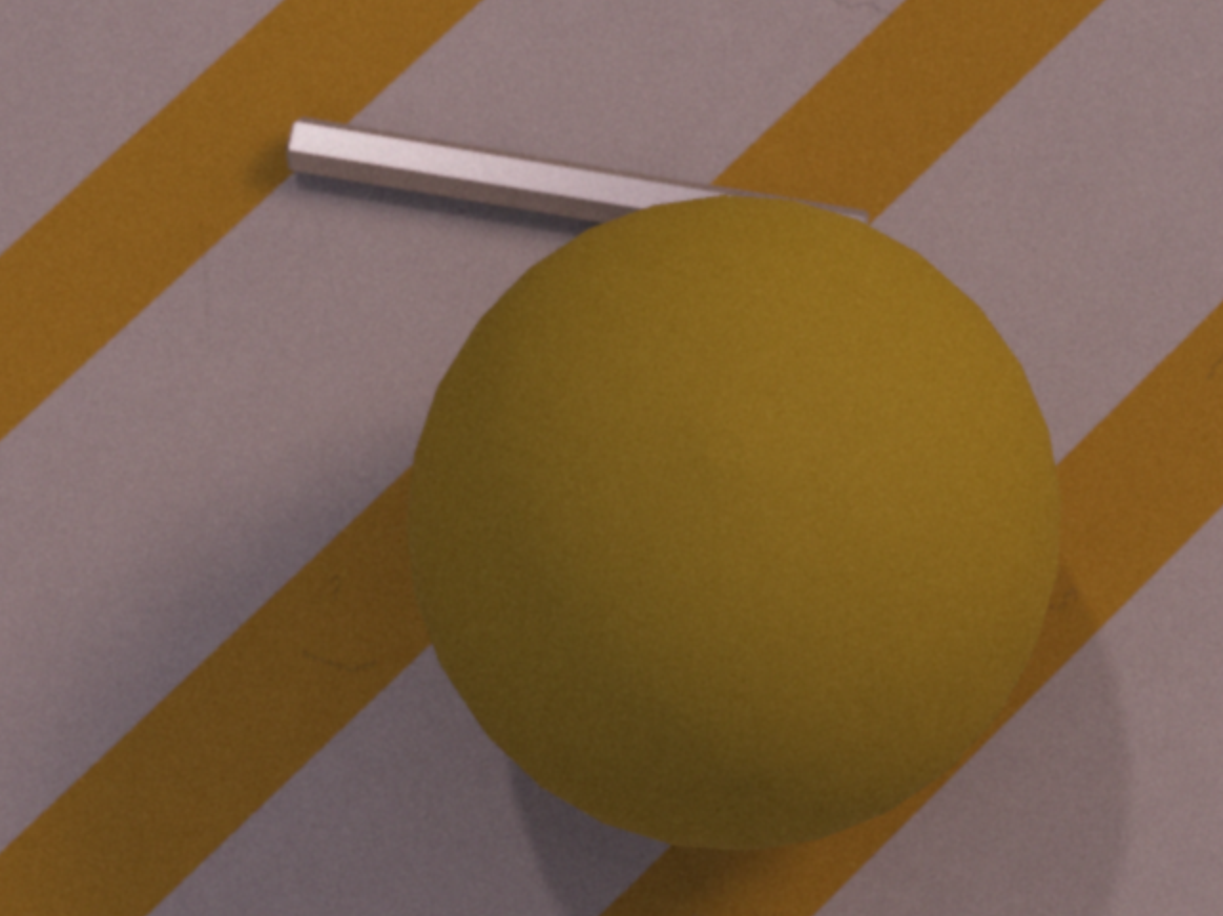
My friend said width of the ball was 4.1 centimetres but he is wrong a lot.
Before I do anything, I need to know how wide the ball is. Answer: 4.4 centimetres.
